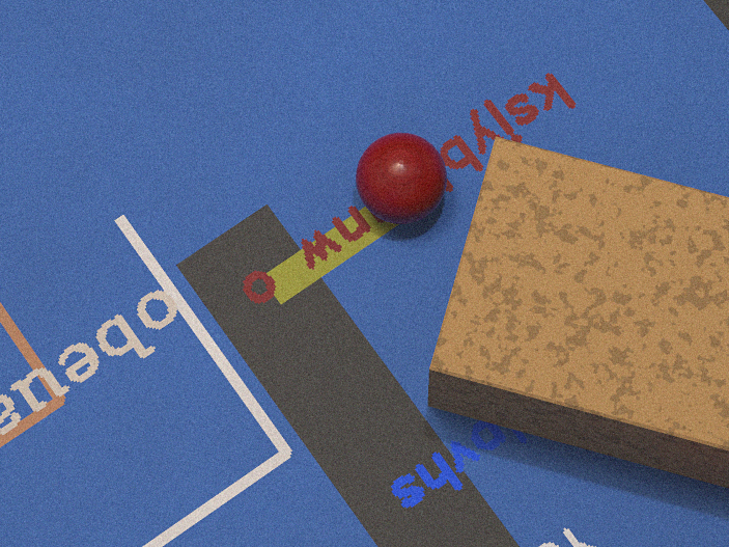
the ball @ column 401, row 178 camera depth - 0.683 m
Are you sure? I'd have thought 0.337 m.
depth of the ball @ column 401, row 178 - 0.683 m
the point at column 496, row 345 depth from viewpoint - 0.65 m
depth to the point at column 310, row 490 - 0.683 m
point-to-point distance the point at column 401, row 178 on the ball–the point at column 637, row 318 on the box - 0.084 m
